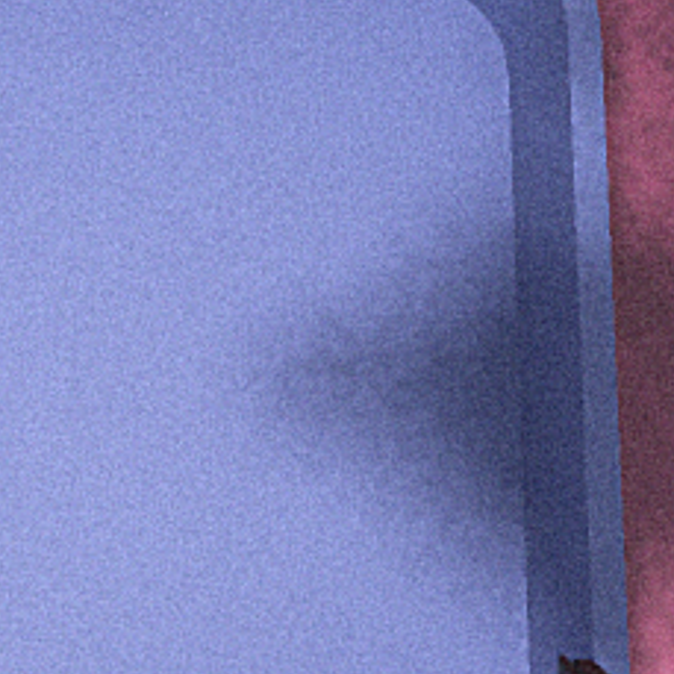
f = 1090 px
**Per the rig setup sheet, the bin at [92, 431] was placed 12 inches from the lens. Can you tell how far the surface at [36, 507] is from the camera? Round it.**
The surface at [36, 507] sits 12 inches from the camera.

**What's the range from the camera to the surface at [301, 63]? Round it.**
The camera is separated from the surface at [301, 63] by 12 inches.

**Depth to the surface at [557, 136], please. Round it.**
In camera coordinates, the surface at [557, 136] has a depth of 10 inches.

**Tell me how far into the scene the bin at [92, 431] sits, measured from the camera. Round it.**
Measured from the camera, the bin at [92, 431] is 12 inches away.

